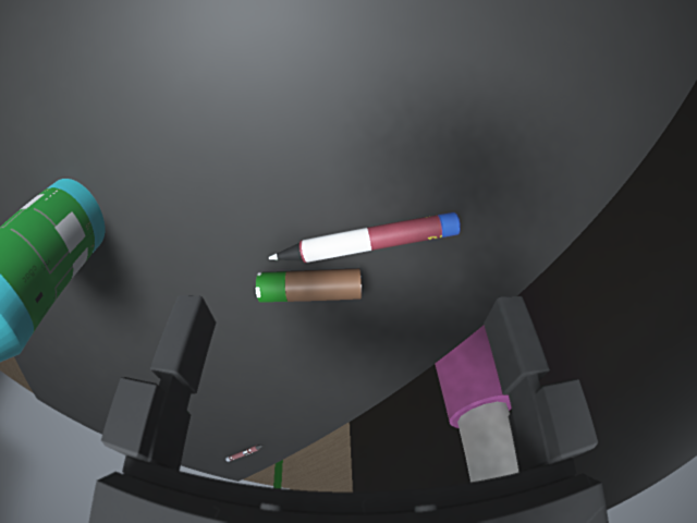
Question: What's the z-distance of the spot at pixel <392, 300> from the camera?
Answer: About 0.24 meters.

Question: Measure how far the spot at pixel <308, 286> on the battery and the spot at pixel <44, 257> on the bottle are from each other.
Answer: About 0.173 meters.

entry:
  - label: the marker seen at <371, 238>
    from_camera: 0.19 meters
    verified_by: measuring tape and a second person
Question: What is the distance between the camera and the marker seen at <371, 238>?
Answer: 0.19 meters.

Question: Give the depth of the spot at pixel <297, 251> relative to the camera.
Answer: About 0.195 meters.

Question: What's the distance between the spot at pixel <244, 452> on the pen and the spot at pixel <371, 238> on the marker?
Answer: About 0.457 meters.

